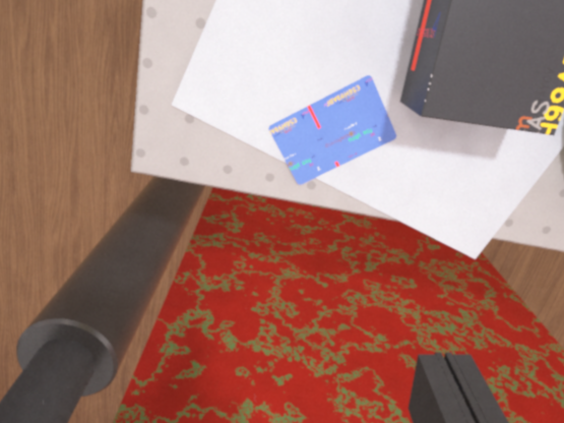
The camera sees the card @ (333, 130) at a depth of 339 mm.
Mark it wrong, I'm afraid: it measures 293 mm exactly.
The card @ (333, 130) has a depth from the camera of 293 mm.
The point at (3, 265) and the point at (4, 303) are 117 mm apart.
